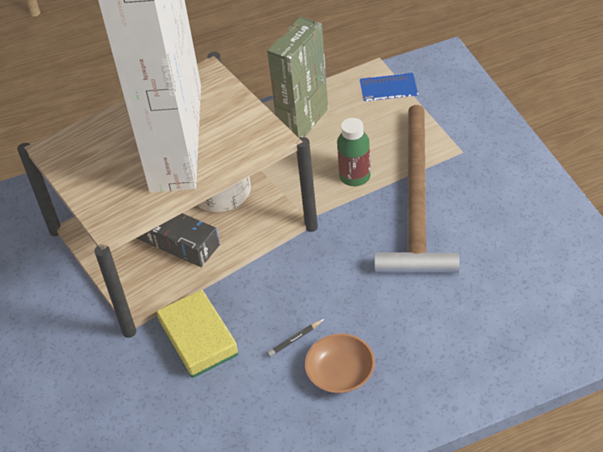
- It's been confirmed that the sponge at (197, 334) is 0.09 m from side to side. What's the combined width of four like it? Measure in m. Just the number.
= 0.36
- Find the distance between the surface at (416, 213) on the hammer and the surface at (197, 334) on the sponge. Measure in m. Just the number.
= 0.45
